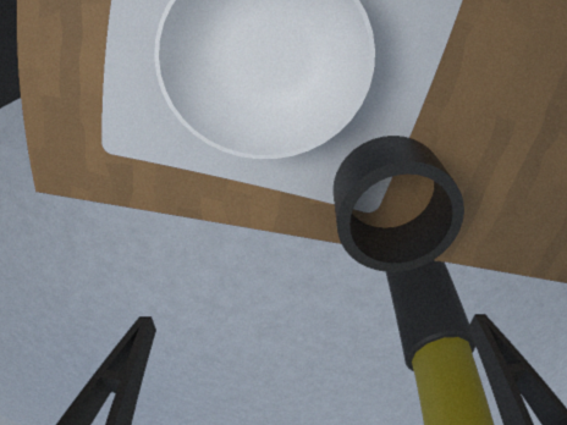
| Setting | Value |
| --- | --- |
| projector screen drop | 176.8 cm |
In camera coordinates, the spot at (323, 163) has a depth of 27.7 cm.
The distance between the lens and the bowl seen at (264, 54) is 23.1 cm.
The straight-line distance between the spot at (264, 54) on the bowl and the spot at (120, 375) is 21.4 cm.
